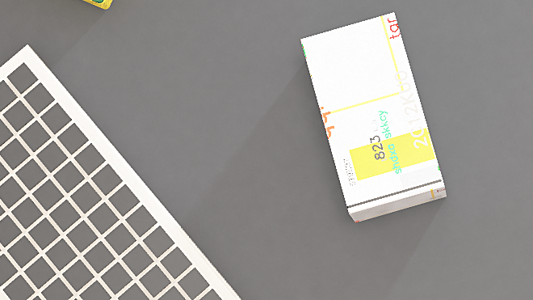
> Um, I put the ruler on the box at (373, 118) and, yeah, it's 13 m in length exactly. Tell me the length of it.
Roughly 13 centimetres. The 13 m figure must have the wrong number or unit.
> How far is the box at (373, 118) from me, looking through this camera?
139 centimetres
